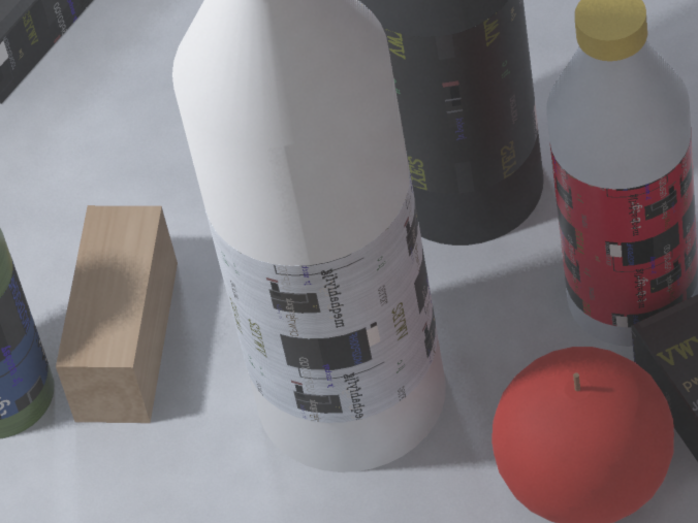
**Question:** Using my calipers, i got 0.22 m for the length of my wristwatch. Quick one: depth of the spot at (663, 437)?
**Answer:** 1.28 m

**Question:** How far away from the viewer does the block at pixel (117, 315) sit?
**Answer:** 1.37 m

